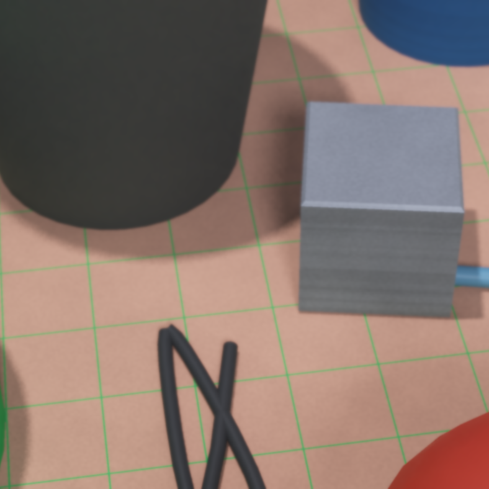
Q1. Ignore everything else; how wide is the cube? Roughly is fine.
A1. About 3 cm

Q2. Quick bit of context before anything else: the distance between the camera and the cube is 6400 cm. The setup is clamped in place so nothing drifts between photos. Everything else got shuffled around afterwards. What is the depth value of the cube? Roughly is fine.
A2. It looks closer to 30 cm, so I'd double-check that 6400 cm.

